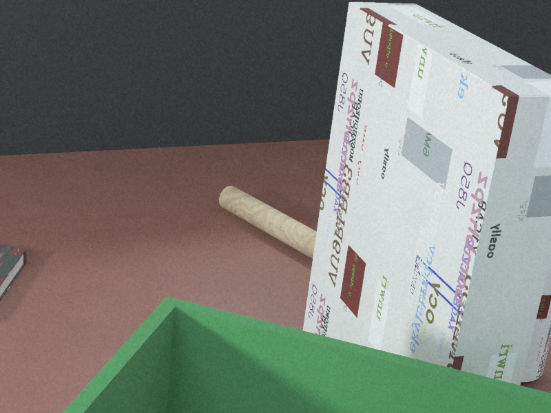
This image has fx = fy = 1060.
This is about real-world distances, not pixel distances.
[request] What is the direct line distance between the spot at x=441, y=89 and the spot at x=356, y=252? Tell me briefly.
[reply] I get 159mm.
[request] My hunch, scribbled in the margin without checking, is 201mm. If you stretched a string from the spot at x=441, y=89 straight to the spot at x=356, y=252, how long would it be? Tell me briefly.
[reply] approx 159mm
